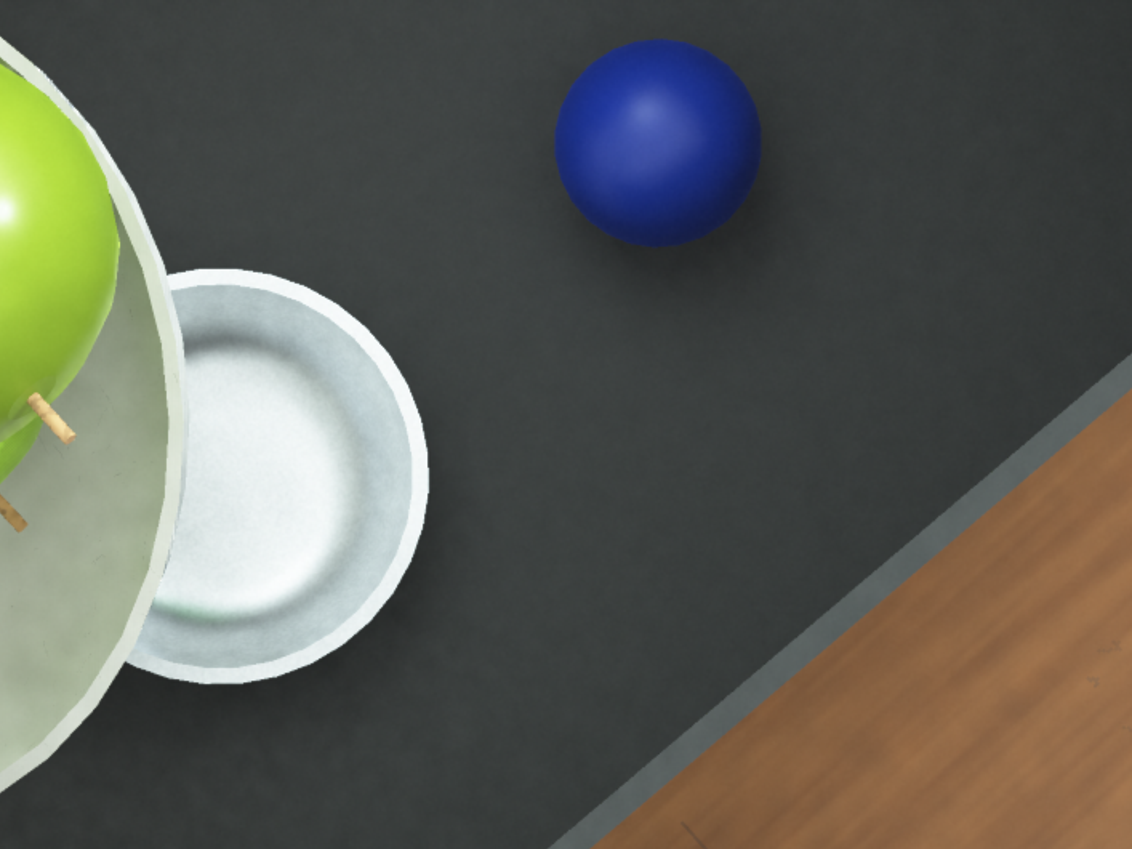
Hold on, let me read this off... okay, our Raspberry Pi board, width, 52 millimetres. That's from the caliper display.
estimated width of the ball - 39 millimetres.
